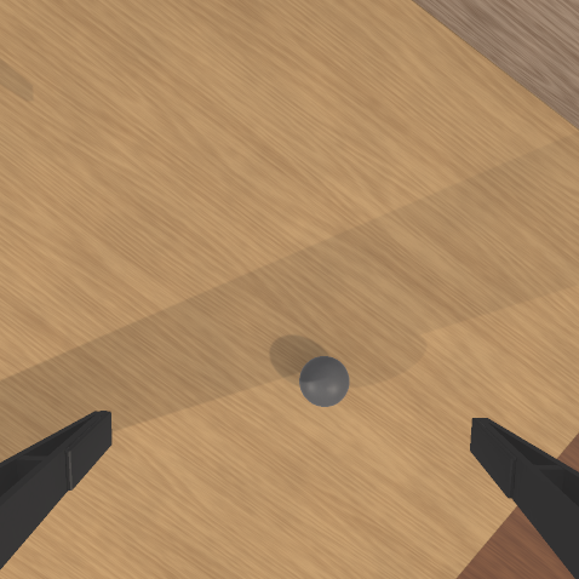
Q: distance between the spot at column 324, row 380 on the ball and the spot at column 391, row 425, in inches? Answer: 3.6 inches
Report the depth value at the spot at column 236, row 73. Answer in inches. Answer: 15.1 inches
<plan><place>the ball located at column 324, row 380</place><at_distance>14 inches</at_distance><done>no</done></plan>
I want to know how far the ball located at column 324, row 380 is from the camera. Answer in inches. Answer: 14.2 inches
